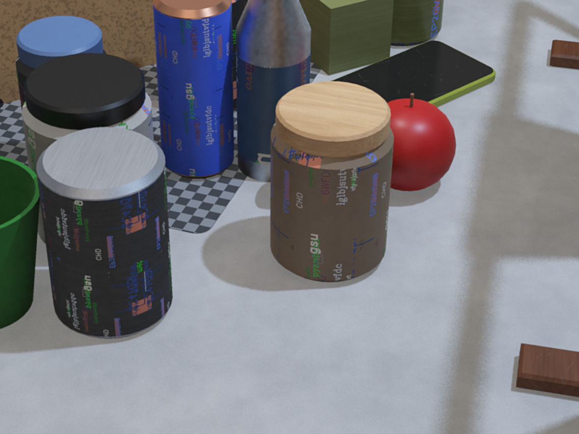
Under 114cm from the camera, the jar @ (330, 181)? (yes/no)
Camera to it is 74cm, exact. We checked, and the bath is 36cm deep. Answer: Yes
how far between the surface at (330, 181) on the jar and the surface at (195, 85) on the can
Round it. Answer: Approximately 15cm
